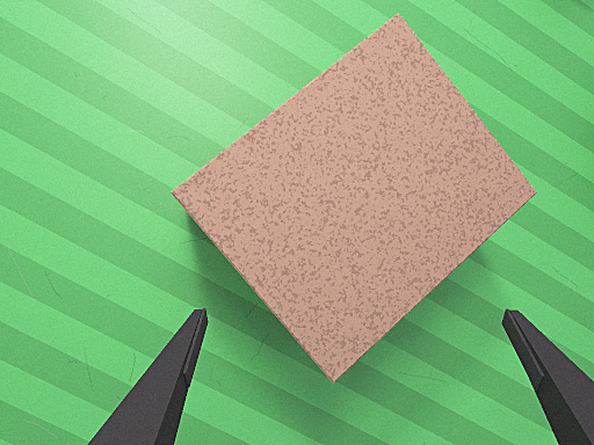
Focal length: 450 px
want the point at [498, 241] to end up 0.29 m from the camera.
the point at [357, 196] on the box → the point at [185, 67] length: 0.134 m
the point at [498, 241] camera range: 0.281 m
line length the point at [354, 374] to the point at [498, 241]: 0.123 m
